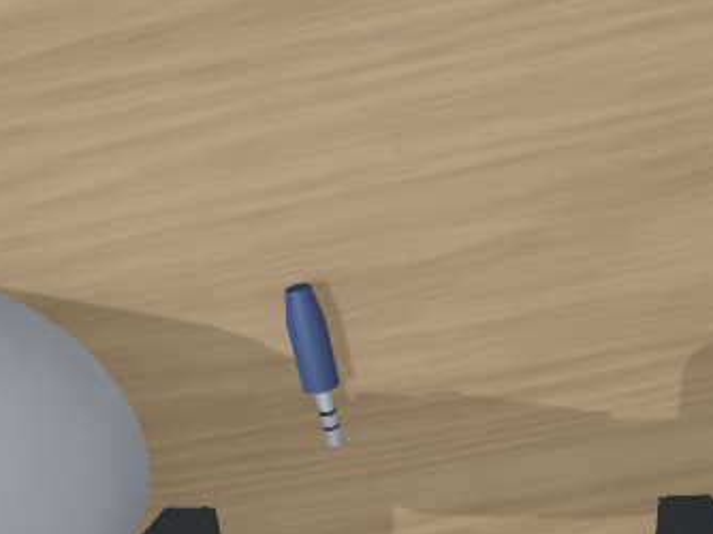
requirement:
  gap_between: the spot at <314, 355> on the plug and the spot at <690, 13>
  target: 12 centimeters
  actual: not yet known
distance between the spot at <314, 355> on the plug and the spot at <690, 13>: 9.1 centimeters.
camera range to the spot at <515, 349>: 14 centimeters.
